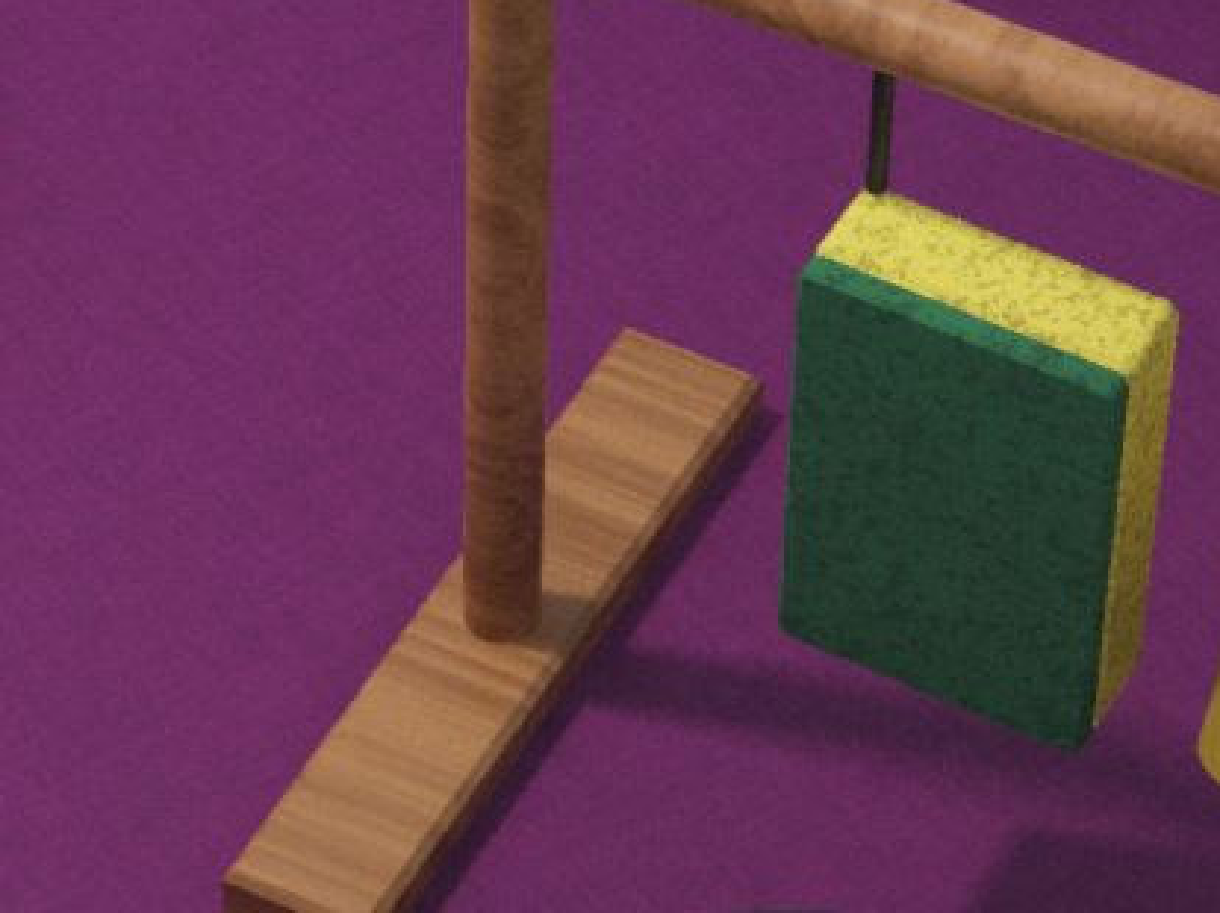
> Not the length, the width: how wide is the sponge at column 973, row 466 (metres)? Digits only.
0.064
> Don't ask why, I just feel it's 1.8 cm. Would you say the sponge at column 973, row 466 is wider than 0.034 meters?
Yep.
